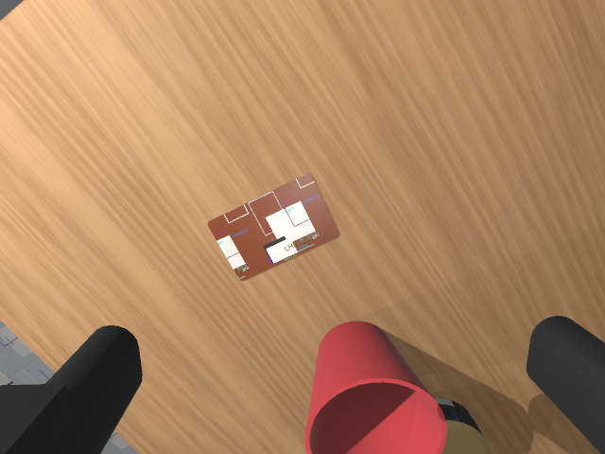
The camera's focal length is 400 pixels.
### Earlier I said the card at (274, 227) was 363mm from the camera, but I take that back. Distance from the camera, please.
297mm

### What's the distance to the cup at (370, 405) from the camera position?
317mm

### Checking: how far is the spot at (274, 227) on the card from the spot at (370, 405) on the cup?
162mm

